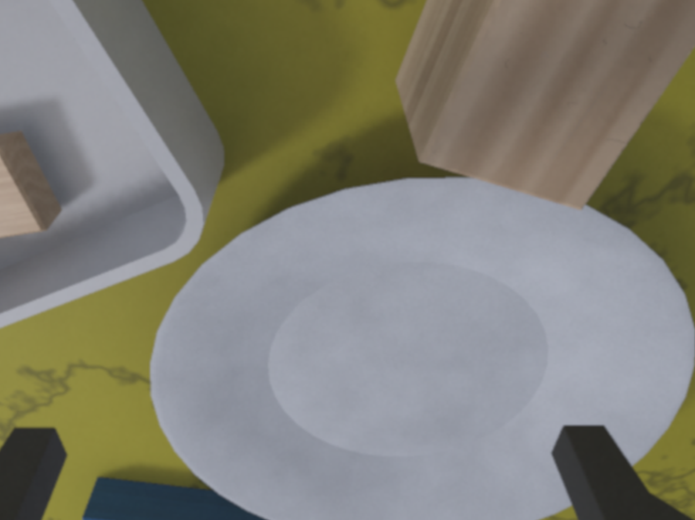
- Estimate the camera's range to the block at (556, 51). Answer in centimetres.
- 10.4 cm
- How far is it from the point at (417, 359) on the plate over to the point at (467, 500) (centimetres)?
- 8.5 cm
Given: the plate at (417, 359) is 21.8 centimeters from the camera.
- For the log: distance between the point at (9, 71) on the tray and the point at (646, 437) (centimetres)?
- 24.8 cm
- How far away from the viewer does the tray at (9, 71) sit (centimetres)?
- 15.1 cm
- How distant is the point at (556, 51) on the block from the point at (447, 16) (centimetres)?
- 3 cm
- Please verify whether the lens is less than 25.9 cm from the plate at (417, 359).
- yes
